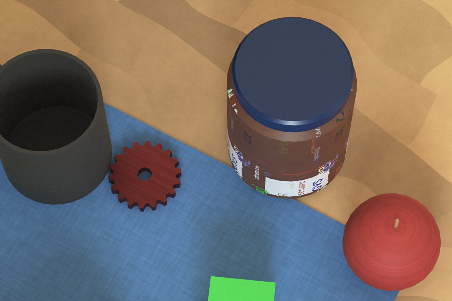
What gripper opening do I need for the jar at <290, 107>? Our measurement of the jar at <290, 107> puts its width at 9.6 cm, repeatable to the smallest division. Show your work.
Real size = 9.6 cm (from the question)
There's nothing to calculate: the width is 9.6 cm.
